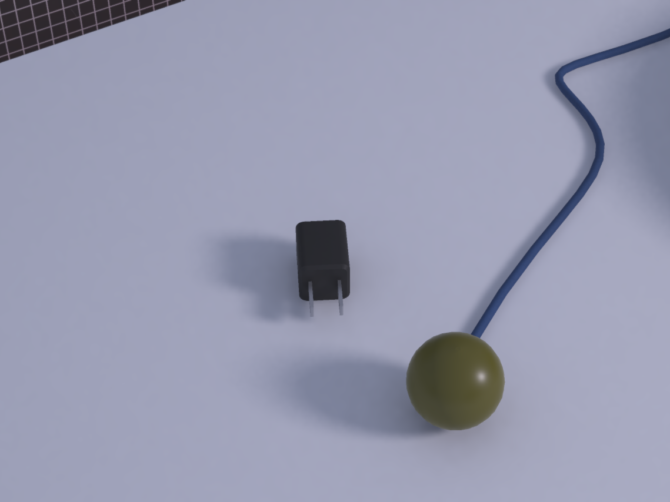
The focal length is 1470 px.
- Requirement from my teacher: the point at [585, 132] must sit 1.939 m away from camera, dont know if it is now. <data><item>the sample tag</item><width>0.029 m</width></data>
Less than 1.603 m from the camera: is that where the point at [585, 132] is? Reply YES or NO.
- YES
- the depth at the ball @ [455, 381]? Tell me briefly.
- The camera depth at the ball @ [455, 381] is 0.577 m.
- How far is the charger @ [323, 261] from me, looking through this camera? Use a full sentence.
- The distance from the camera to the charger @ [323, 261] is 0.639 m.
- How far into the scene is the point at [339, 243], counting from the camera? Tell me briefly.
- The point at [339, 243] sits 0.647 m from the camera.
